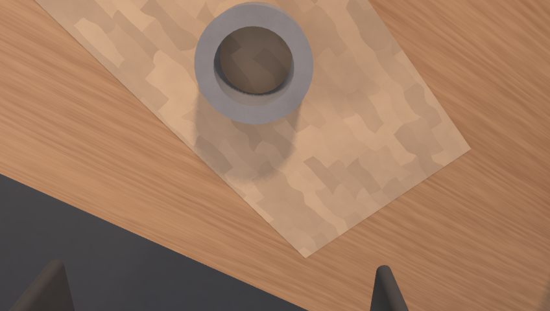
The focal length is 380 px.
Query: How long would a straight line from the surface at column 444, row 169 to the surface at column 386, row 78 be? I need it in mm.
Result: 140mm
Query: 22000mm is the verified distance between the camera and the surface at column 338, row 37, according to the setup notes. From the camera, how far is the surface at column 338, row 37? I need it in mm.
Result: It looks closer to 390mm, so I'd double-check that 22000mm.
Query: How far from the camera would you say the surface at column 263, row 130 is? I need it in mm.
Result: 433mm
